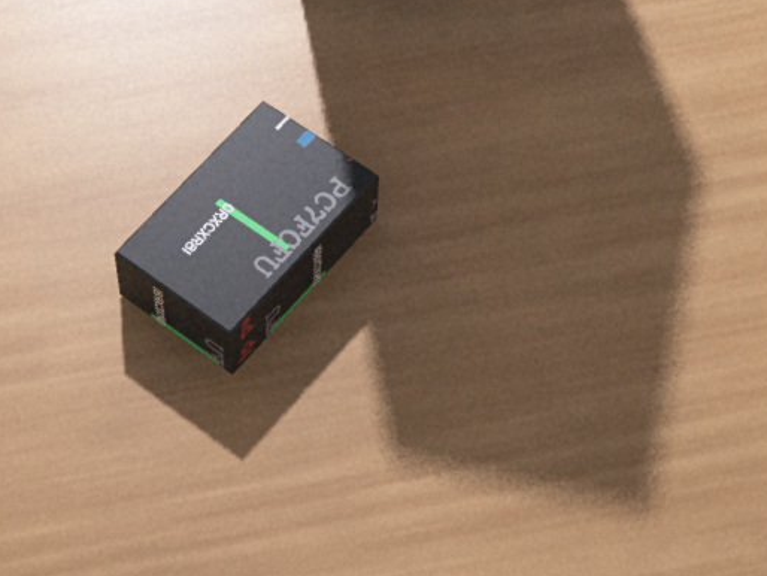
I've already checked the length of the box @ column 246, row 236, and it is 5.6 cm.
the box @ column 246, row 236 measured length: 5.6 cm.
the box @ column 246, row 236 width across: 3.8 cm.
